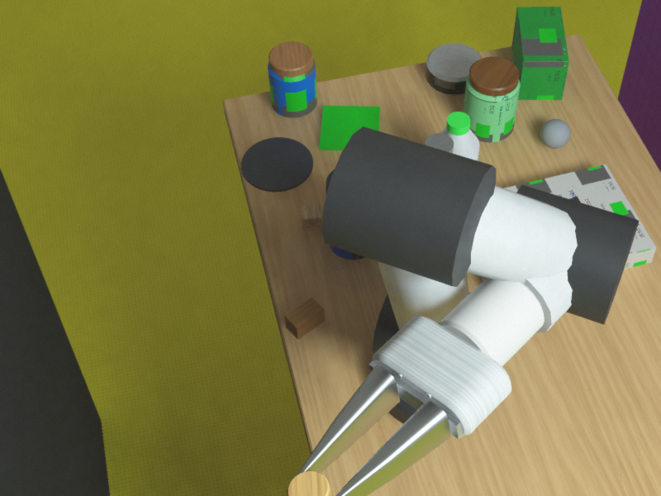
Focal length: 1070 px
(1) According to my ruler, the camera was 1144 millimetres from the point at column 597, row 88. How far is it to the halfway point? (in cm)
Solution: 57.2 centimeters
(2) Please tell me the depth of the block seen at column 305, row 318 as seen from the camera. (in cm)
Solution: About 94.6 centimeters
